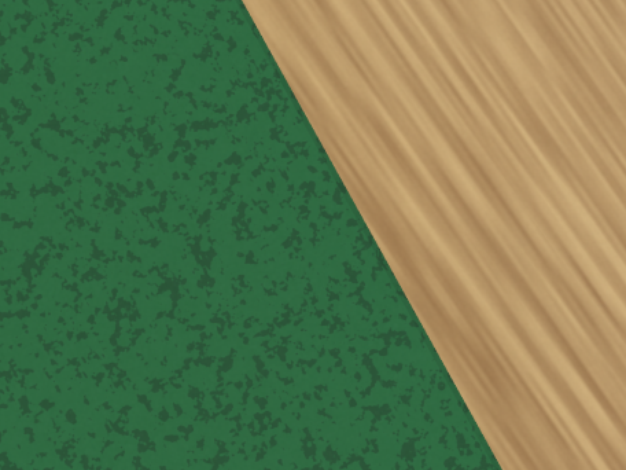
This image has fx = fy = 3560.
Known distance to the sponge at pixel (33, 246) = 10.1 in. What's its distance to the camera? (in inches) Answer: 10.1 in
